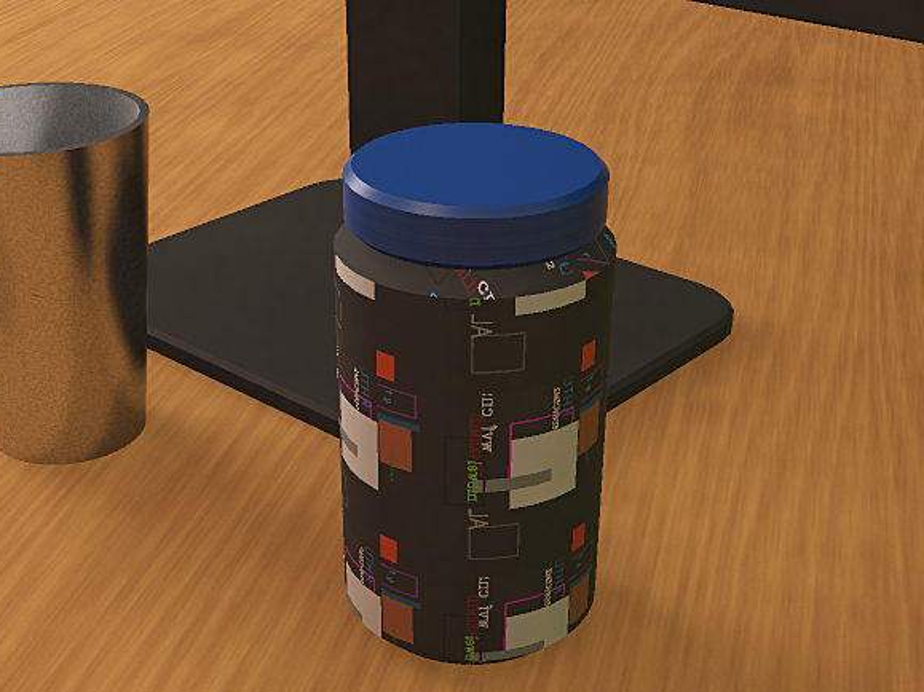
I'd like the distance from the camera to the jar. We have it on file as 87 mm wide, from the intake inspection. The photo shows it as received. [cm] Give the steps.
True span = 8.7 cm (given)
Endpoints: (339, 393), (607, 393)
Span in the image = 607 − 339 = 268 px
Focal length ≈ 1470 px
Depth = focal length × true span ÷ span in the image = 1470 × 8.7 ÷ 268 = 47.7 cm
